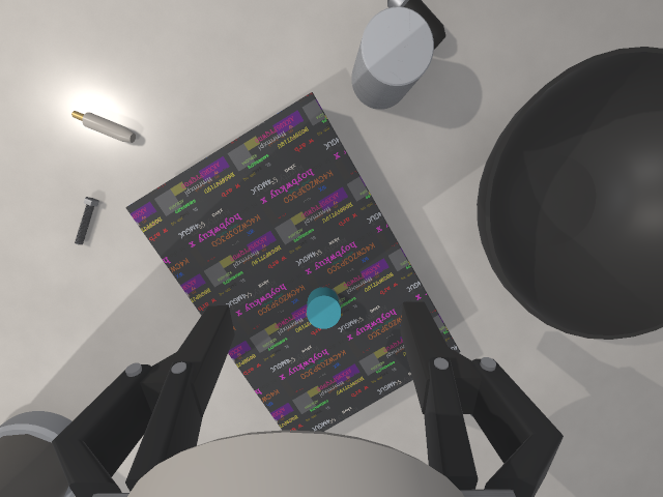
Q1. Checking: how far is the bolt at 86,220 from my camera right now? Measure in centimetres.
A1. 26.6

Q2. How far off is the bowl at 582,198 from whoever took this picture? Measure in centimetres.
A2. 28.6

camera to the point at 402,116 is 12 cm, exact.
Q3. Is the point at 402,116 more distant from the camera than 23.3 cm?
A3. no

